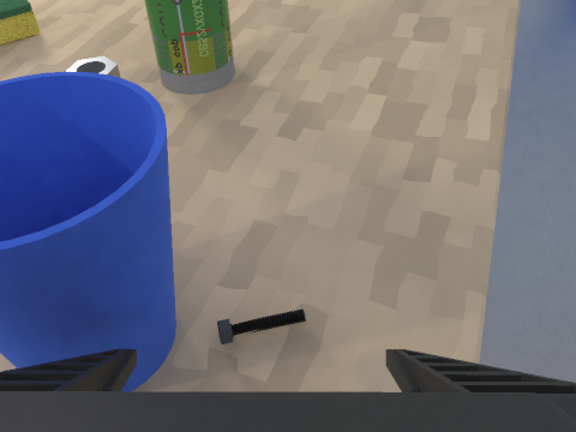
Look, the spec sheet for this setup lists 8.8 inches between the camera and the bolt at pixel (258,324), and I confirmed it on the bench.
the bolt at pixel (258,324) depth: 8.8 inches.
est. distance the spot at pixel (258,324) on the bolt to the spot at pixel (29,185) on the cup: 4.3 inches.
